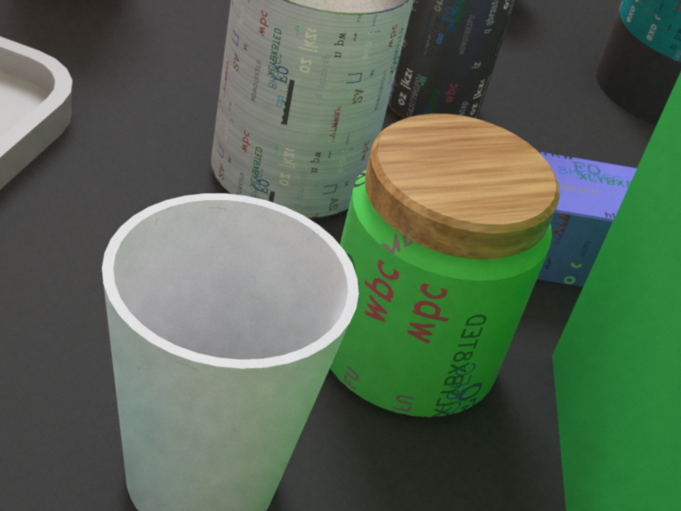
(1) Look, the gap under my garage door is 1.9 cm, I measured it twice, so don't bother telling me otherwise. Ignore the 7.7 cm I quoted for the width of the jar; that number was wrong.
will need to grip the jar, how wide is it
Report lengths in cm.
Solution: 6.8 cm
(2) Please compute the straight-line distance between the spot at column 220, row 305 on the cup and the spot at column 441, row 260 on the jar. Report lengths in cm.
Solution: 7.4 cm
